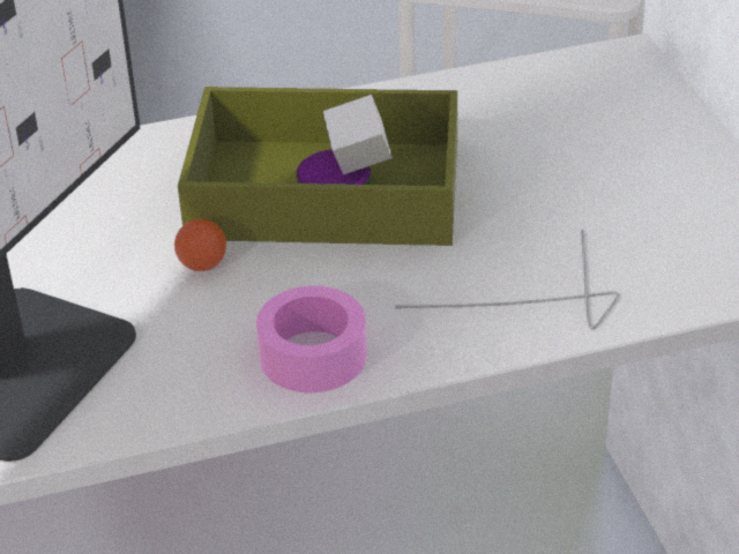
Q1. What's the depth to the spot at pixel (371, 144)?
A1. 1.82 meters.

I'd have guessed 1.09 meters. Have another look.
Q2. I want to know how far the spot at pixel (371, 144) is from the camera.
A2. 1.82 meters.

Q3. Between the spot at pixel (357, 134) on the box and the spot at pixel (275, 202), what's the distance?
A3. 0.12 meters.

